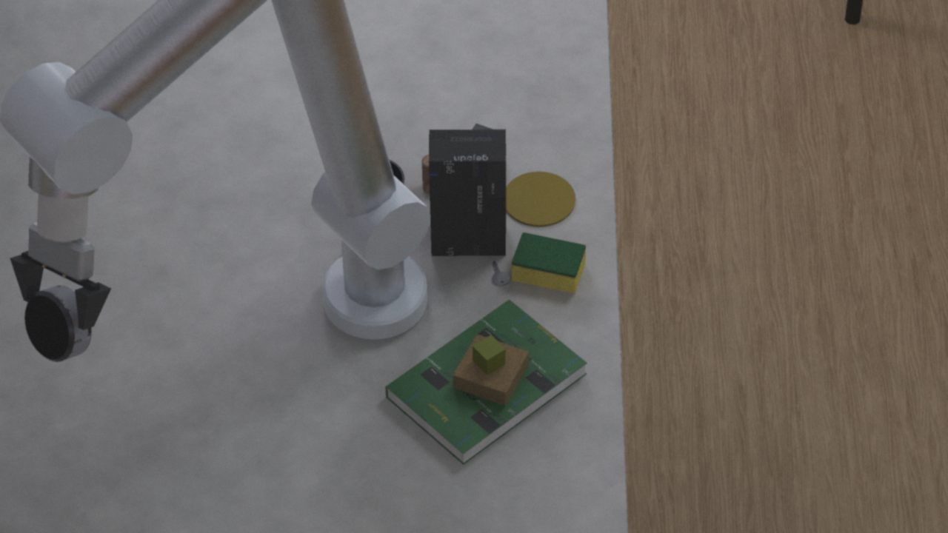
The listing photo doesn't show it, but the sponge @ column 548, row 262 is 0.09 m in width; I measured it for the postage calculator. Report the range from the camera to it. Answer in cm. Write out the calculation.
True size = 9.0 cm, as given
Edges: (514, 255), (582, 269)
Size in pixels = sqrt((582 - 514)^2 + (269 - 255)^2) = 69 px
Focal length: about 2650 px
Depth = focal length * true size / size in pixels = 2650 * 9.0 / 69 = 345.7 cm
